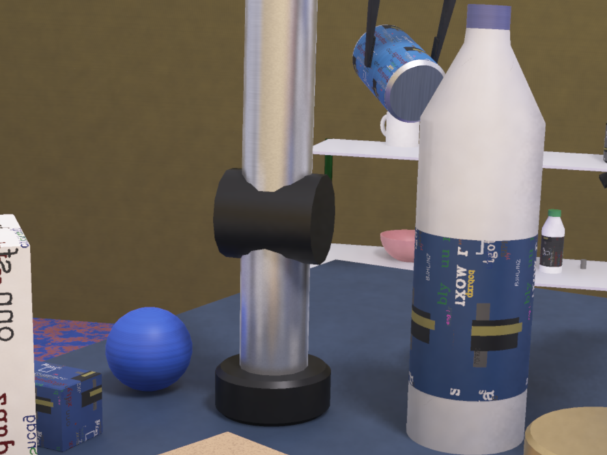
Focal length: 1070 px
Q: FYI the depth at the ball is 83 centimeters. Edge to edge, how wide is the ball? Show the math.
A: Distance ~ 83.0 cm (your figure)
Edges: (118, 379), (179, 318)
Apparent size = sqrt((179 - 118)**2 + (379 - 318)**2) = 86 px
Real size = distance * apparent size / focal length = 83.0 * 86 / 1070 = 6.7 cm
